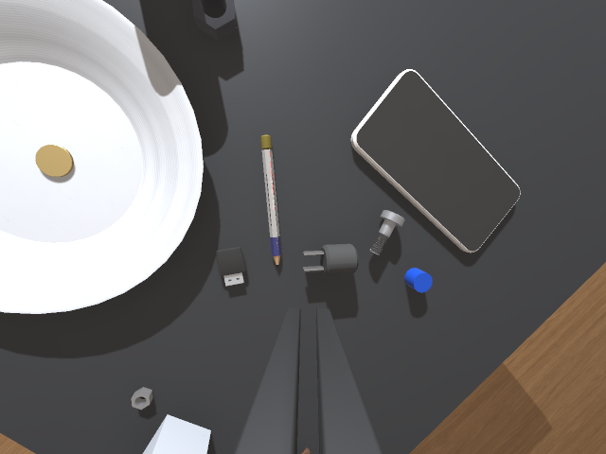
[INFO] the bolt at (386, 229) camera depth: 0.21m
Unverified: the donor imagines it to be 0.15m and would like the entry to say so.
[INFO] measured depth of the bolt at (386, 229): 0.21m
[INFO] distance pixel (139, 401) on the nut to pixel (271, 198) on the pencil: 0.19m
